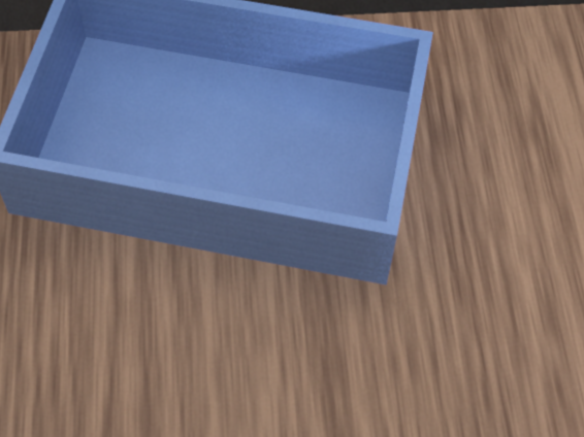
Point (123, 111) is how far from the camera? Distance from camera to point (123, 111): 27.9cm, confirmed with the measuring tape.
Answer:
27.9cm
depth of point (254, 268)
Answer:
Roughly 25.9cm
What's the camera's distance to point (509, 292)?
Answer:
Roughly 25.7cm
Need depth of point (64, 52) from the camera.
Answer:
Roughly 27.6cm
